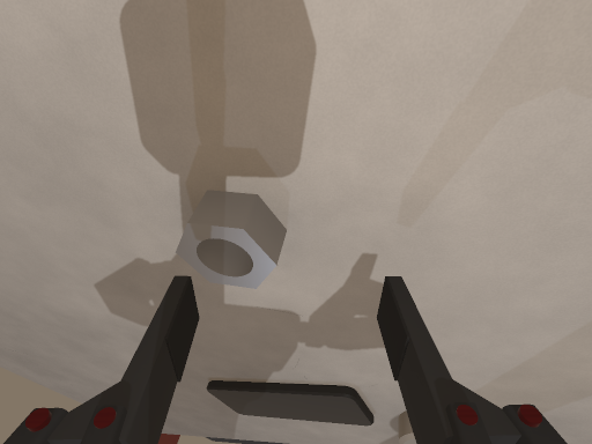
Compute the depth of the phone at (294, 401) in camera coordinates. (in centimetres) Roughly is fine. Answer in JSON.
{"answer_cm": 29}

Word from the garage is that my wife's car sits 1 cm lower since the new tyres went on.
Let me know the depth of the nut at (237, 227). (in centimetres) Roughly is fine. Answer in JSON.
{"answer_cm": 12}

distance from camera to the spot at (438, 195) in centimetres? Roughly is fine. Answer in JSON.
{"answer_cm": 12}

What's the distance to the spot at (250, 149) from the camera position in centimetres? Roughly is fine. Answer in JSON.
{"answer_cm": 12}

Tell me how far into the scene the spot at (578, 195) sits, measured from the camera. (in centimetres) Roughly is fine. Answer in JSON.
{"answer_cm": 11}

